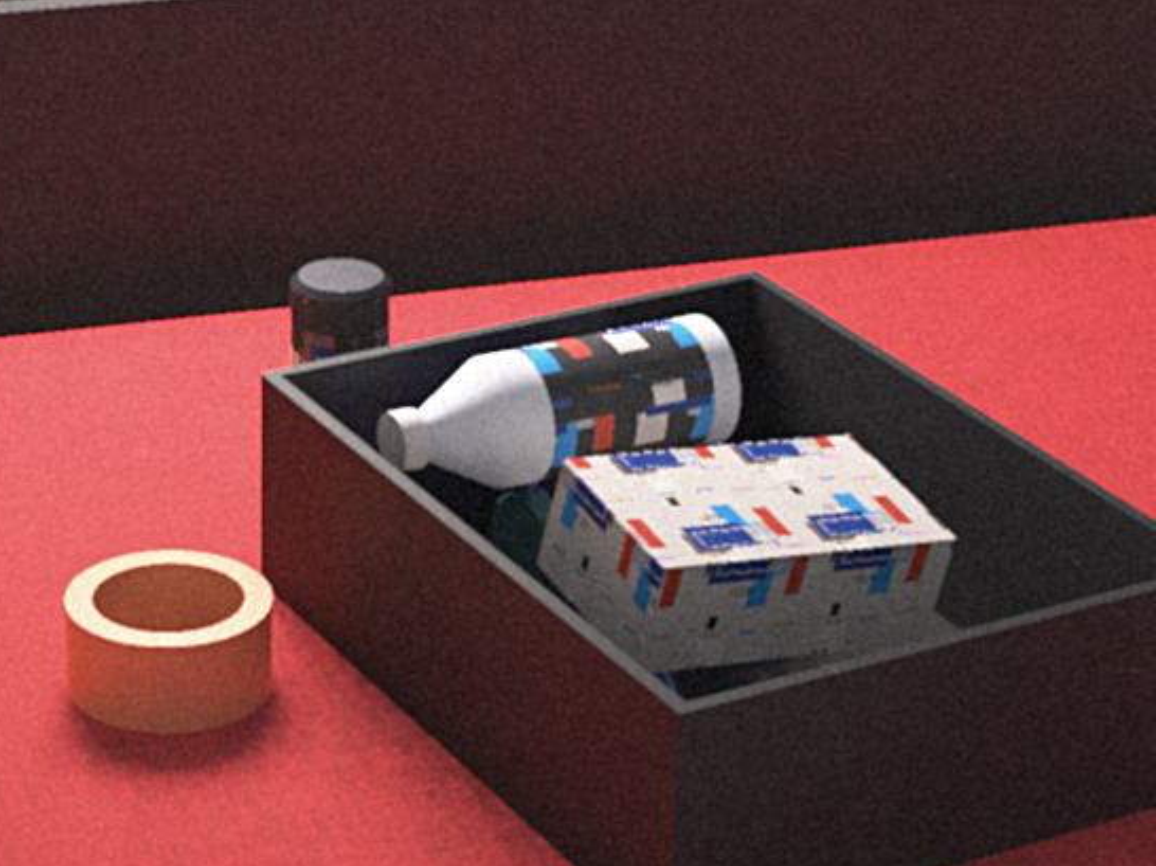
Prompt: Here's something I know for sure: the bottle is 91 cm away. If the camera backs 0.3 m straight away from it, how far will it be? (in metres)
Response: 1.21 m.

